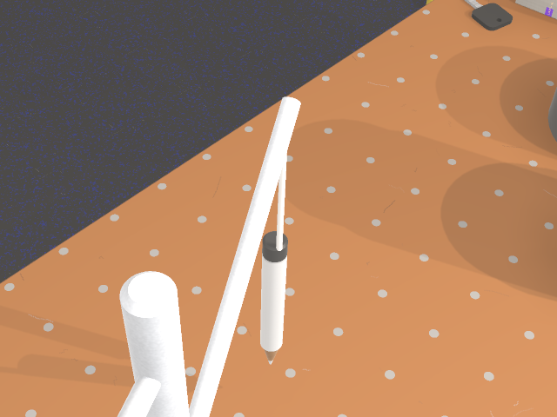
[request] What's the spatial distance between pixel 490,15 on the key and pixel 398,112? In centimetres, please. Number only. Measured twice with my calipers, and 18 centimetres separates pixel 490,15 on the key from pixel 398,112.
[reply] 18
